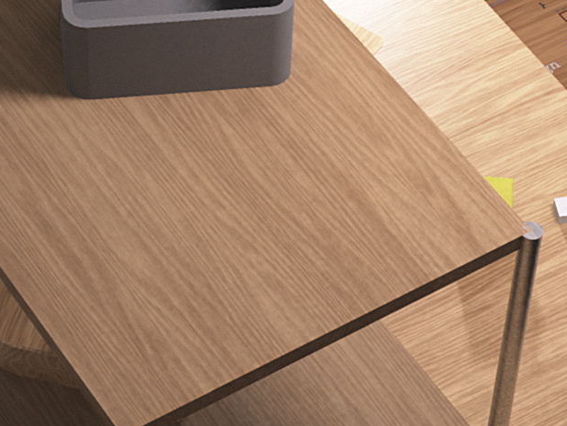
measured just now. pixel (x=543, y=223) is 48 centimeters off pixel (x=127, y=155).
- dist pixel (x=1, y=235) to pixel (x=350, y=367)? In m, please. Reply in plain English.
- Straight line: 0.38 m.
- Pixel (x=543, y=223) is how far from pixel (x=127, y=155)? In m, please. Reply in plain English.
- From what you told me, 0.48 m.
